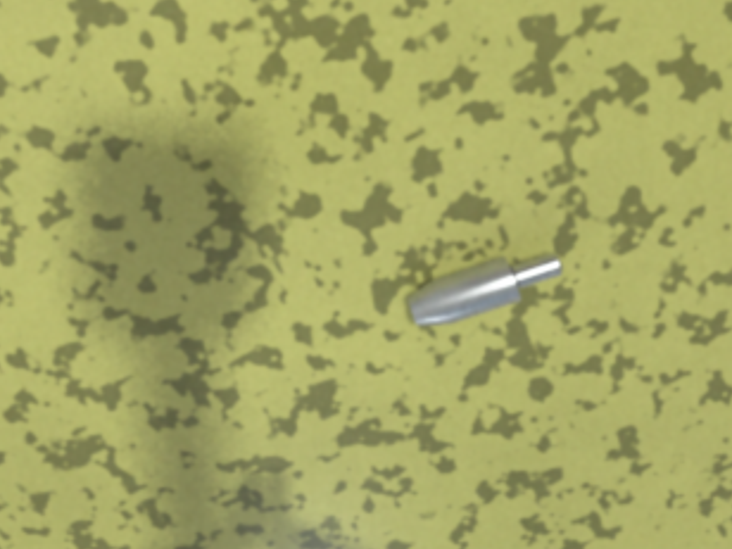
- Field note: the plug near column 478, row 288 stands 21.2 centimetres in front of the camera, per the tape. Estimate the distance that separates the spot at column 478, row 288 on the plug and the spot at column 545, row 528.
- 8.8 centimetres
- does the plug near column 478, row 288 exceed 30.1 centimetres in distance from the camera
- no
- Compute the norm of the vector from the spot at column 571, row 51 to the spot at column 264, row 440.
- 11.8 centimetres
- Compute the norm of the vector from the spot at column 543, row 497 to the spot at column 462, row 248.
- 8.2 centimetres
